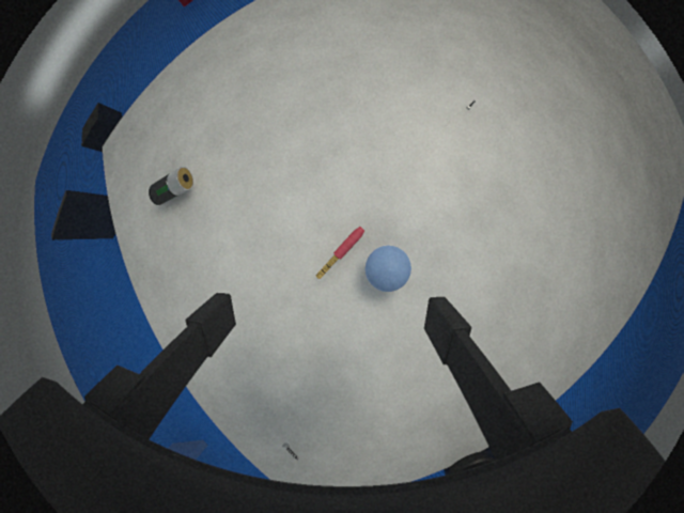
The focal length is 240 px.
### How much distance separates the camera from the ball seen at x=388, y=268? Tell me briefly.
The ball seen at x=388, y=268 has a depth from the camera of 19.5 centimeters.

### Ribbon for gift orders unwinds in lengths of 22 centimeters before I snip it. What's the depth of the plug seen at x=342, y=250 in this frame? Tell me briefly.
The camera is separated from the plug seen at x=342, y=250 by 23.2 centimeters.

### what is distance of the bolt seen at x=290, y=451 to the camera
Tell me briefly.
Seen from the camera, the bolt seen at x=290, y=451 lies at a depth of 26.2 centimeters.

